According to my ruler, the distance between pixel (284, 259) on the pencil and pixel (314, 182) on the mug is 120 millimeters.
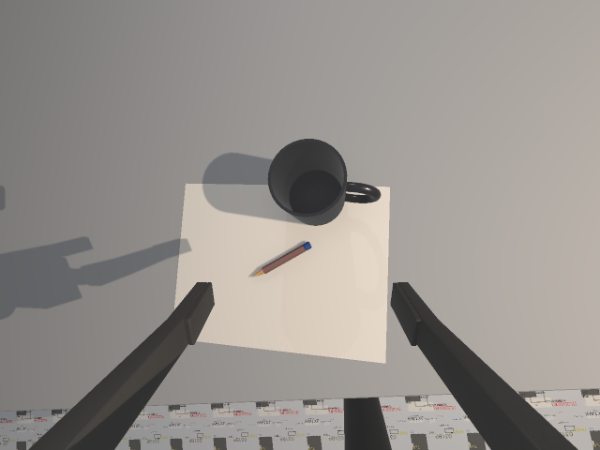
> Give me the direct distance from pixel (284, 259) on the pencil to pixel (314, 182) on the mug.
120 millimeters.
